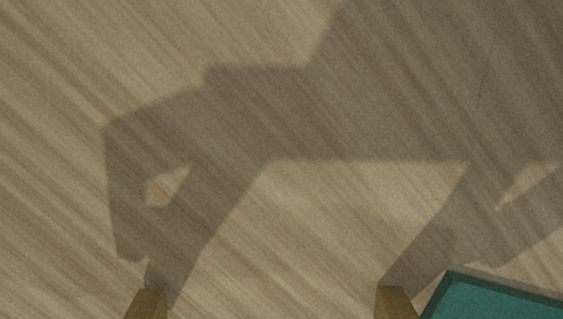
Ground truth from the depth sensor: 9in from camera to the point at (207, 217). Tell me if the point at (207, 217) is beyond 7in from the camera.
Yes
